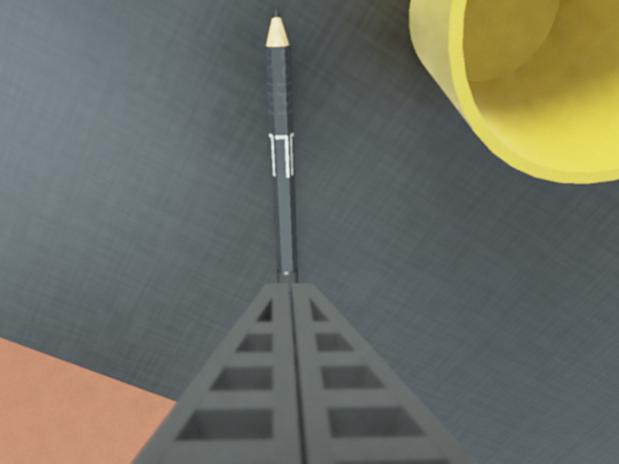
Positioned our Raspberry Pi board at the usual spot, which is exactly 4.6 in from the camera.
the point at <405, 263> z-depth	8.6 in.
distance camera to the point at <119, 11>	6.3 in.
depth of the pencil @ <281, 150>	7.1 in.
